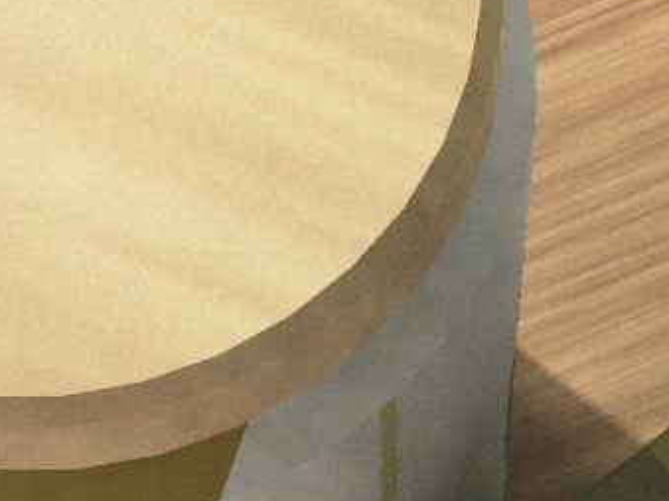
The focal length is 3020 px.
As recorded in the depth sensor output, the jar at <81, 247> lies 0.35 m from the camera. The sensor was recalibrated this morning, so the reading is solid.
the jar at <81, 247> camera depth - 0.35 m
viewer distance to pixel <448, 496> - 0.44 m
